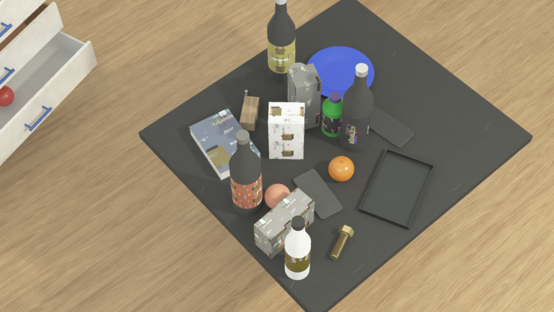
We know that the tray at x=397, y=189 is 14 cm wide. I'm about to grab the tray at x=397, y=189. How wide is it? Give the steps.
True size = 14.0 cm (from the question)
Answer: 14.0 cm
